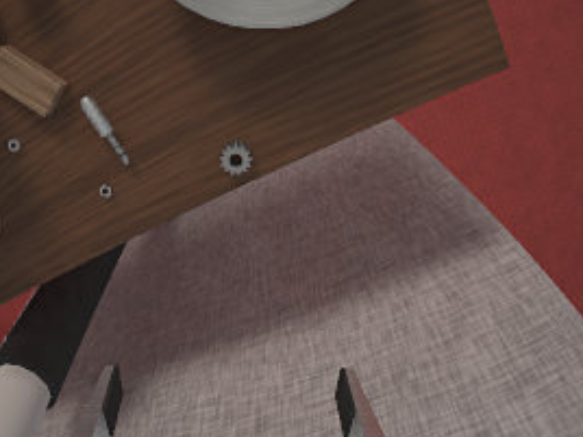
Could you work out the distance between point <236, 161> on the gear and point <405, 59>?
Around 15.9 centimetres.
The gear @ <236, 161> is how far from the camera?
Around 37.3 centimetres.
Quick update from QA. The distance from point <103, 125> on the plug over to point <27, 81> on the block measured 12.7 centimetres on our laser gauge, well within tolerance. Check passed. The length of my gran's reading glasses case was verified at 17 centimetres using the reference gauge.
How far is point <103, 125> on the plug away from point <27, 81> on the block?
12.7 centimetres.
